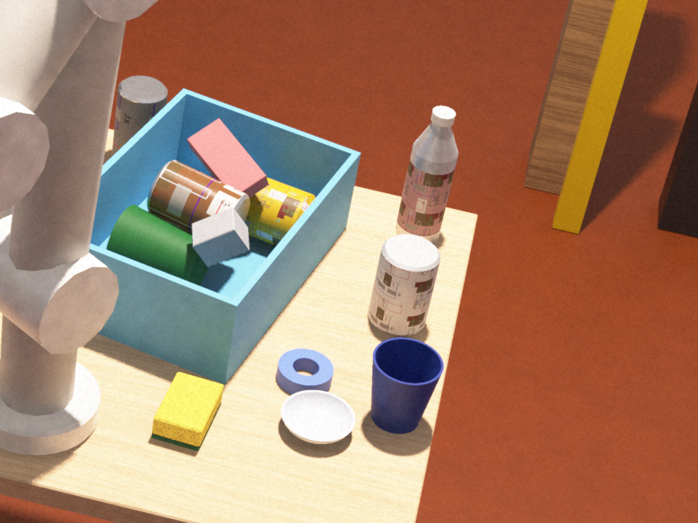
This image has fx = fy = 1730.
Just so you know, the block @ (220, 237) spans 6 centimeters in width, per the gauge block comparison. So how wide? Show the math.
Physical size ~ 6.0 cm (your figure)
Answer: 6.0 cm
